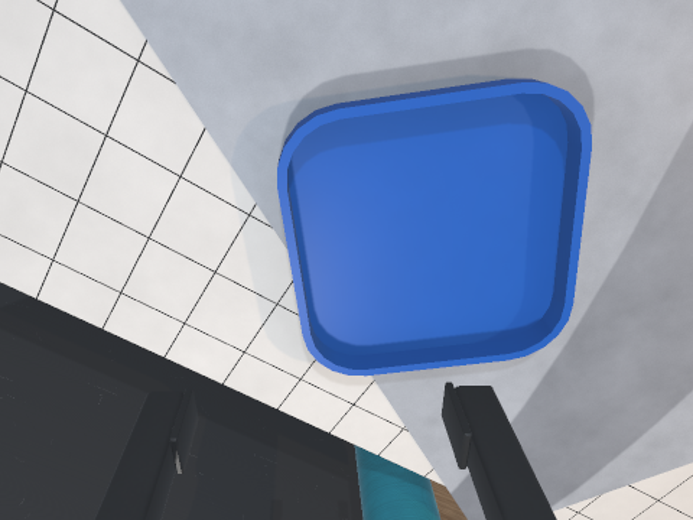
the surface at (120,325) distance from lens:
39.4 cm
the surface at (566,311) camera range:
39.1 cm
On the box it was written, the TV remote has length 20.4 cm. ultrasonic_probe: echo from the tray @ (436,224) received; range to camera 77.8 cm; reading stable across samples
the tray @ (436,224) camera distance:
77.8 cm
